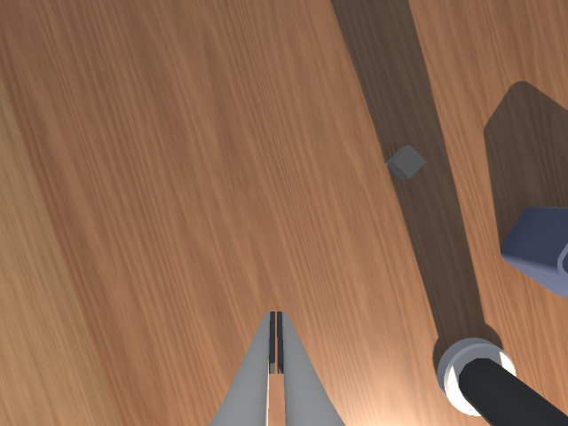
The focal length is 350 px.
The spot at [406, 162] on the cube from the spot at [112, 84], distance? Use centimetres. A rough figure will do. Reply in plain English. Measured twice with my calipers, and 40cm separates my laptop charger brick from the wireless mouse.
A straight line from the spot at [406, 162] on the cube to the spot at [112, 84] would be 34cm long.
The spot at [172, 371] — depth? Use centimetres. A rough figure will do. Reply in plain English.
The camera sees the spot at [172, 371] at a depth of 42cm.
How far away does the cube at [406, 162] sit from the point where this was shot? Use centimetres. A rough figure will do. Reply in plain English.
The cube at [406, 162] has a depth from the camera of 39cm.
